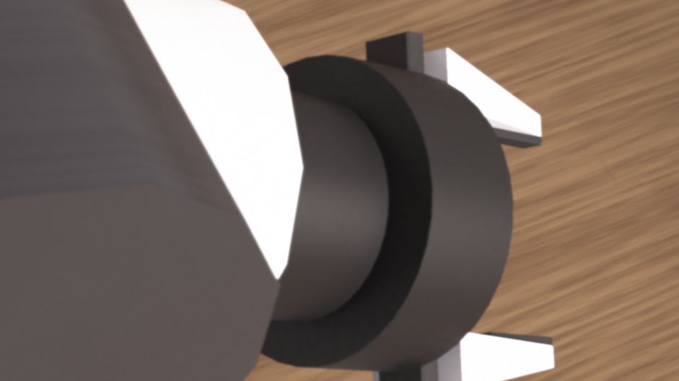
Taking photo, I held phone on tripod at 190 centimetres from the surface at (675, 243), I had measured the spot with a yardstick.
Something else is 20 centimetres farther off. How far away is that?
210 centimetres
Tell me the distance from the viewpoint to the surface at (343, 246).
42 centimetres
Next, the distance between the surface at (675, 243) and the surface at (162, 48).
157.4 centimetres
